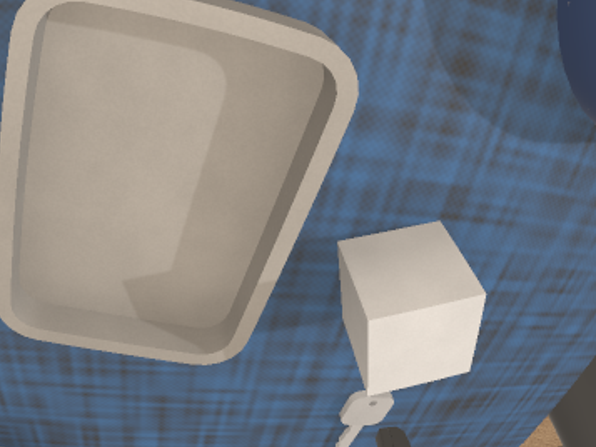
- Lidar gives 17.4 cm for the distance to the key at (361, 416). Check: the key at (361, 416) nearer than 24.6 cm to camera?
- Yes.
